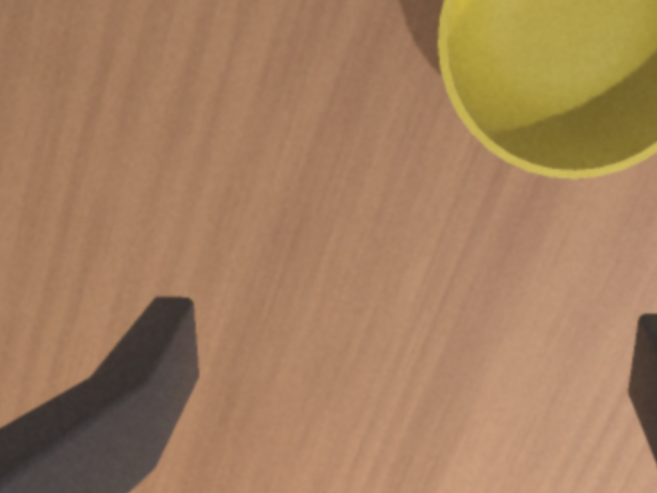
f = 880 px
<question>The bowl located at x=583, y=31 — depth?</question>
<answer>12.4 inches</answer>
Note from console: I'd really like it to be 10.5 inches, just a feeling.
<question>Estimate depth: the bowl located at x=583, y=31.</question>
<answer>12.4 inches</answer>
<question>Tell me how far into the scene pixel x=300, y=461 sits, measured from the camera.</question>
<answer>15.6 inches</answer>
